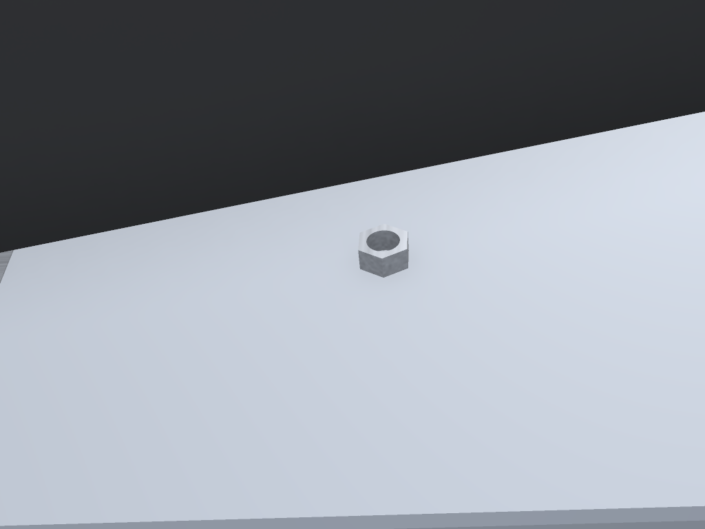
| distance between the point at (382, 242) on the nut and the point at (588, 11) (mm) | 88 |
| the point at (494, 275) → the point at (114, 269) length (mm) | 103 |
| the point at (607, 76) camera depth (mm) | 294 |
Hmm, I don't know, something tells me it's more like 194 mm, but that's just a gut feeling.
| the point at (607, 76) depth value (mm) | 294 |
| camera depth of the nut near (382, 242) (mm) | 269 |
